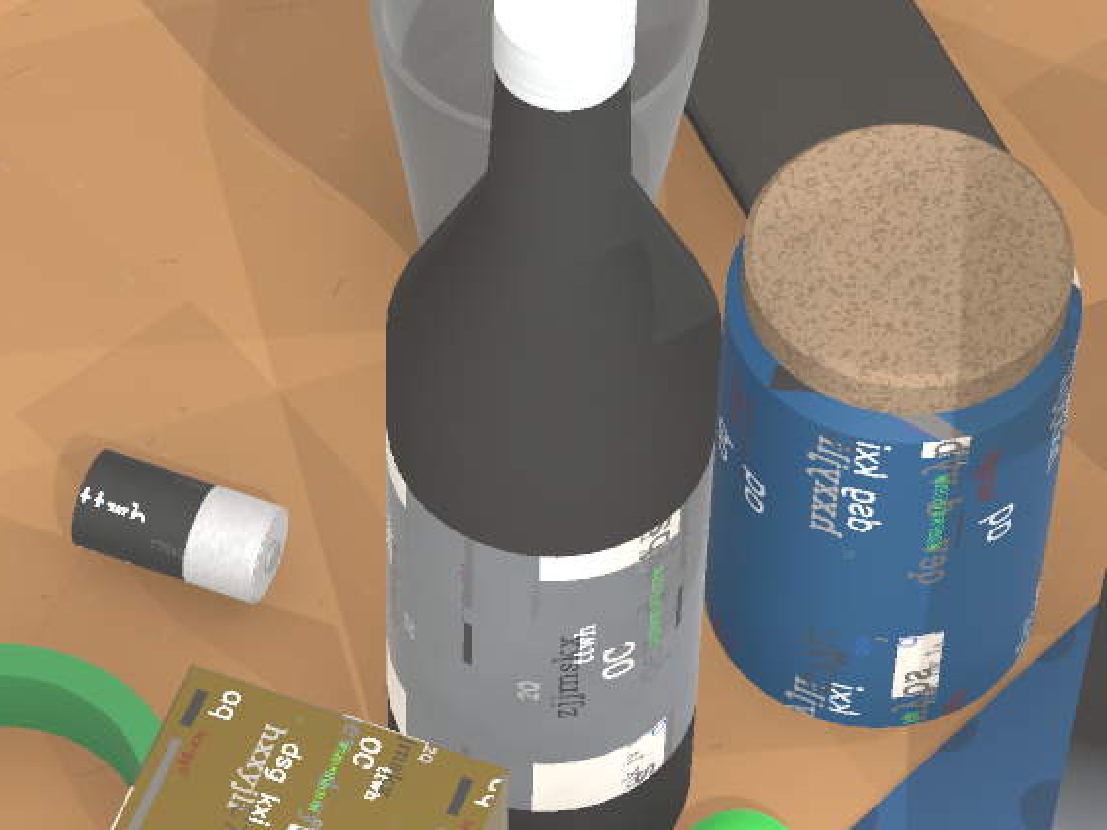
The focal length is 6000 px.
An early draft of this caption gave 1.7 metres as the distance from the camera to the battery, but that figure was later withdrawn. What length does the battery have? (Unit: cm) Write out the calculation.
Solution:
Distance from the camera ≈ 153.0 cm
Edge pixels: (81, 493), (278, 559)
Apparent size = sqrt((278 - 81)^2 + (559 - 493)^2) = 208 px
Actual size = distance from the camera * apparent size / focal length = 153.0 * 208 / 6000 = 5.3 cm
